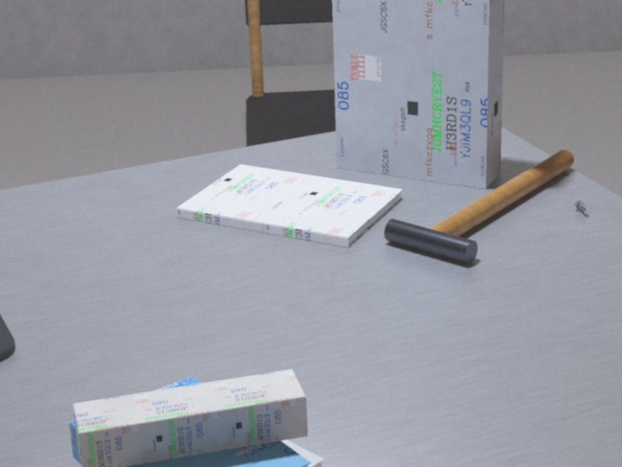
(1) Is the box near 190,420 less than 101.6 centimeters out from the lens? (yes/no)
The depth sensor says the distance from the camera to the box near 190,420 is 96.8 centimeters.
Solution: Yes
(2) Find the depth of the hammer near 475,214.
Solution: 144.4 centimeters
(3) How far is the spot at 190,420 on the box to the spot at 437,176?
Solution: 67.9 centimeters
